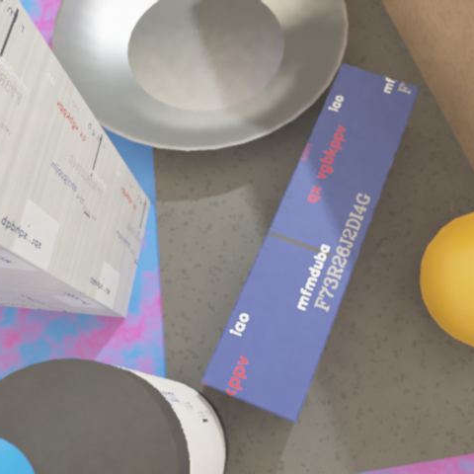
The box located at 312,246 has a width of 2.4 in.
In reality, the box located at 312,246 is 2.4 in wide.
